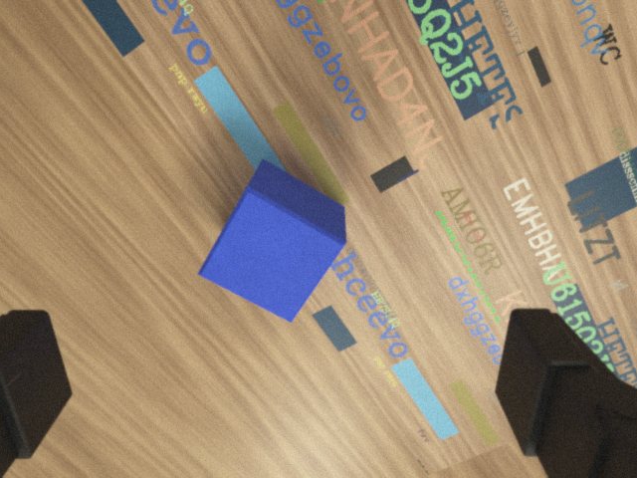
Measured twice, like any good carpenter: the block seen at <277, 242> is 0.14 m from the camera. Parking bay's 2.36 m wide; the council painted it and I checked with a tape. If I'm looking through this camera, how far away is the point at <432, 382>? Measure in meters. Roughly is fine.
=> ~0.2 m
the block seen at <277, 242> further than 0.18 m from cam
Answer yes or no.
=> no
